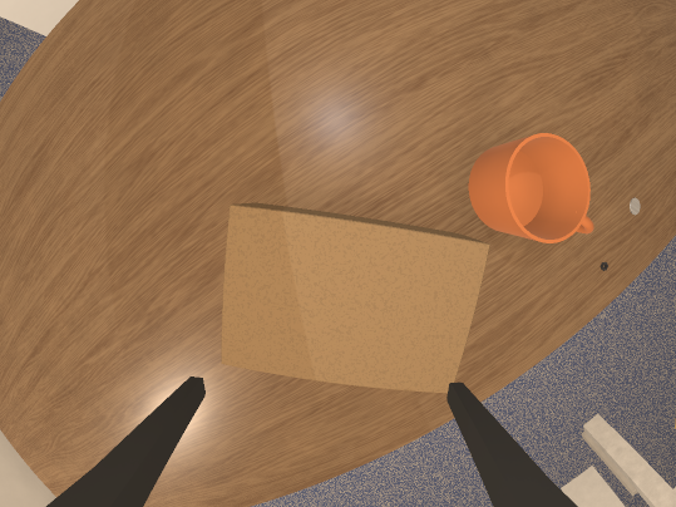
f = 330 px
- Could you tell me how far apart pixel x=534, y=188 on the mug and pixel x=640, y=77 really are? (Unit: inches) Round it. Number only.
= 11
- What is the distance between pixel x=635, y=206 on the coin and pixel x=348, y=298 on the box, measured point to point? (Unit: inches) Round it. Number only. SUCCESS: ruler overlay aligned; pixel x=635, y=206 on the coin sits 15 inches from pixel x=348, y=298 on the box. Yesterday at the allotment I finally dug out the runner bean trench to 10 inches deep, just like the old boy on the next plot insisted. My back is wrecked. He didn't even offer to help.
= 15
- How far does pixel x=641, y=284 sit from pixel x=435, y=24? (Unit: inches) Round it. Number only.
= 72
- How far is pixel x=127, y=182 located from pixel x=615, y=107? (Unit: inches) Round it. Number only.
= 23
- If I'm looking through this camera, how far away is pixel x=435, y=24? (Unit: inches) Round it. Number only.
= 11
